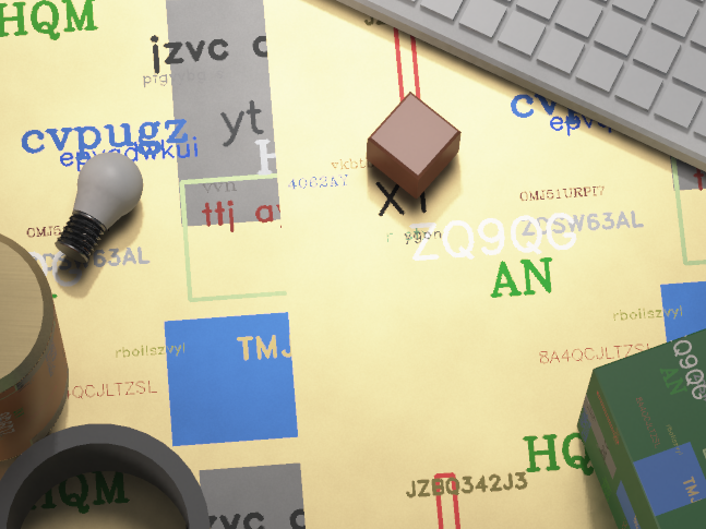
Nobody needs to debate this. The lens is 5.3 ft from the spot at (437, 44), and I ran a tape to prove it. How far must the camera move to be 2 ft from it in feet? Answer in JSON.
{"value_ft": 3.3}
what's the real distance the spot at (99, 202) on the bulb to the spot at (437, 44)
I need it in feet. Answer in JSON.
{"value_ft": 0.6}
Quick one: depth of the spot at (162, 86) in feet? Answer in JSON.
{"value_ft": 5.3}
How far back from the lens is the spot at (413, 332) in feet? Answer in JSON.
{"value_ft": 5.2}
